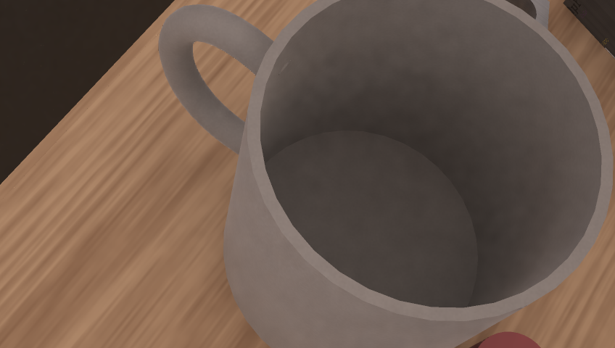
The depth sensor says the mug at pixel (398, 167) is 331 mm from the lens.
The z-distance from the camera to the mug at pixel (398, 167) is 331 mm.
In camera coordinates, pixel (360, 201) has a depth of 323 mm.
